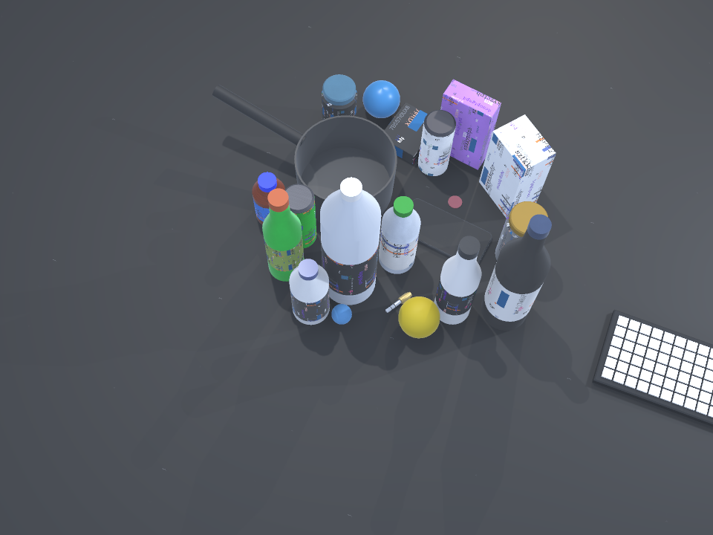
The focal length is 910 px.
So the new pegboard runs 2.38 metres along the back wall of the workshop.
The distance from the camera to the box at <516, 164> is 1.44 metres.
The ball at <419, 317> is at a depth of 1.42 metres.
